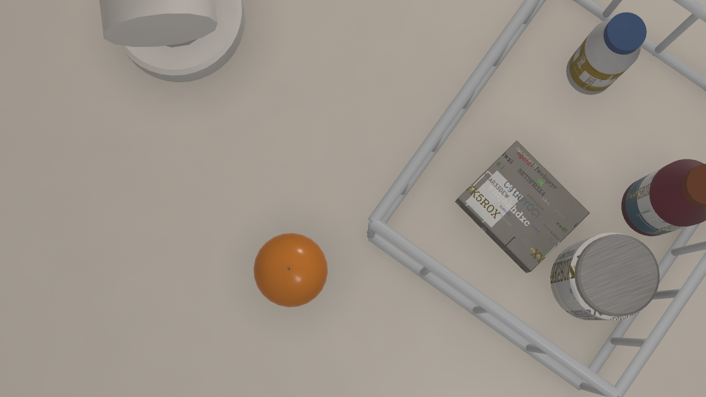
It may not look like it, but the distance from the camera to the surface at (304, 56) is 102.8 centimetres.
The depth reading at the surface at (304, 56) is 102.8 centimetres.
